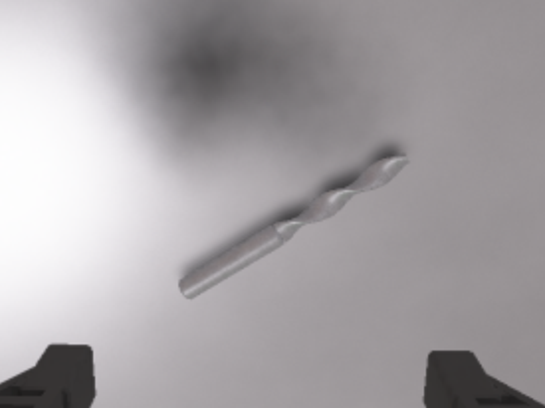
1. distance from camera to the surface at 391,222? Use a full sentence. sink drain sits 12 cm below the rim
Measured from the camera, the surface at 391,222 is 19.2 cm away.
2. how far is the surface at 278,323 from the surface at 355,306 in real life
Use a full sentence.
The 3D distance between the surface at 355,306 and the surface at 278,323 comes to 2.6 cm.
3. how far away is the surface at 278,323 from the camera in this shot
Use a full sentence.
The distance between the lens and the surface at 278,323 is 20.4 cm.
